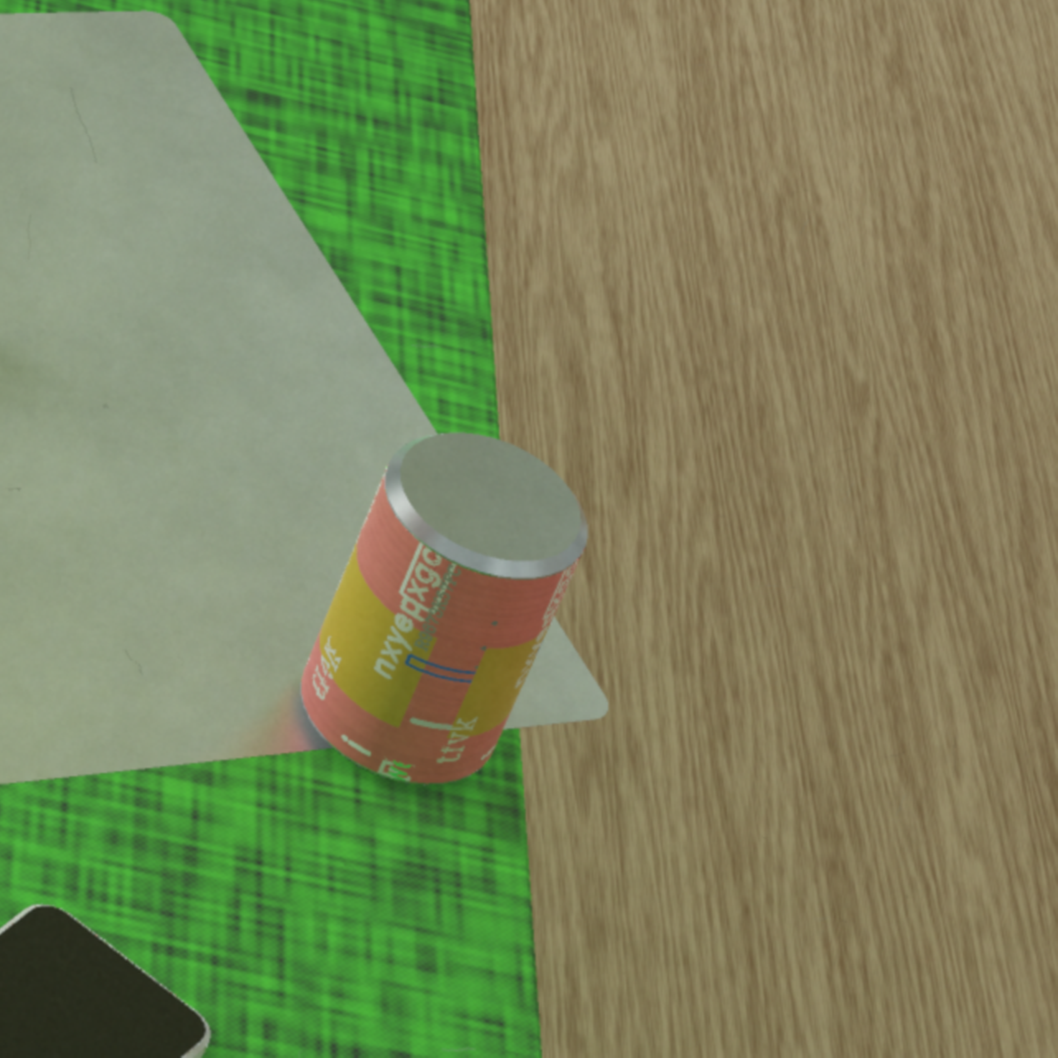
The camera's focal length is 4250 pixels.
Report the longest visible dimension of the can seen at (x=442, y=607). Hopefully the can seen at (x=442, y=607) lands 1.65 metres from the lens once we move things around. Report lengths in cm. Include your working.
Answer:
Depth ~ 150.3 cm
Endpoints: (369, 770), (513, 446)
Size in pixels = sqrt((513 - 369)**2 + (770 - 446)**2) = 355 px
Actual size = depth * size in pixels / focal length = 150.3 * 355 / 4250 = 12.6 cm
